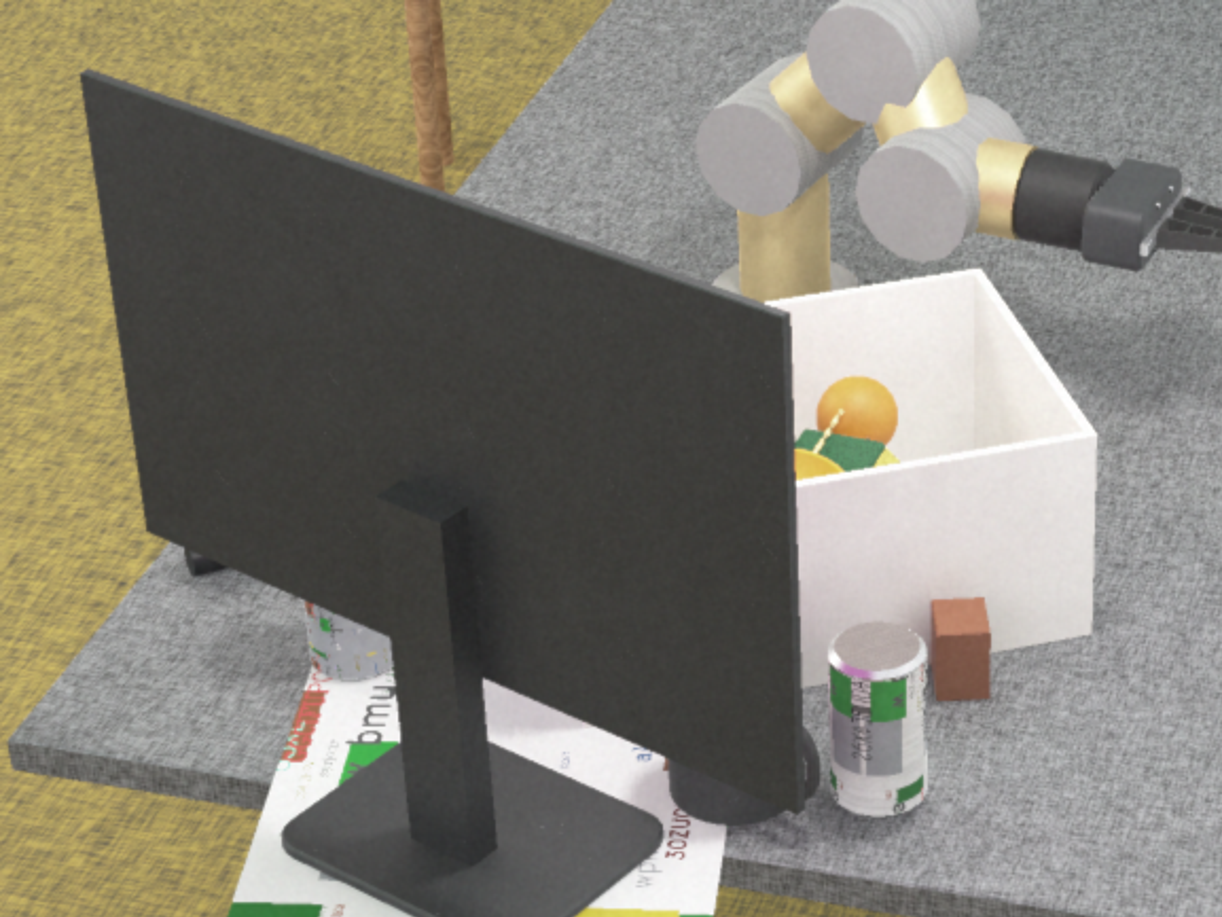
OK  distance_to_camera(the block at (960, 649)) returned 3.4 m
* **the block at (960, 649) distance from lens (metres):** 3.4
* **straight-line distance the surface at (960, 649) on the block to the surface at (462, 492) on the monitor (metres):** 0.6
